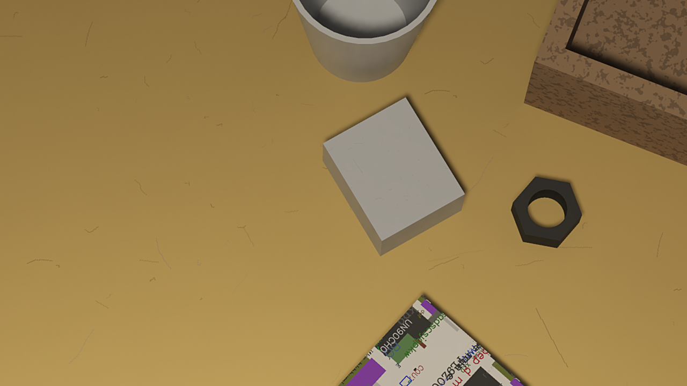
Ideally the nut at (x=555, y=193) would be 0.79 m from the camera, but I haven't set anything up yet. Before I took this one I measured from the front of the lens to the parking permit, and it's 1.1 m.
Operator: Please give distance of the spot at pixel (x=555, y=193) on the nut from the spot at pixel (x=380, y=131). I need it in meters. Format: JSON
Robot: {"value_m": 0.1}
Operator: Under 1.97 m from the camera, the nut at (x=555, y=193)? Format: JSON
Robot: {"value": true}
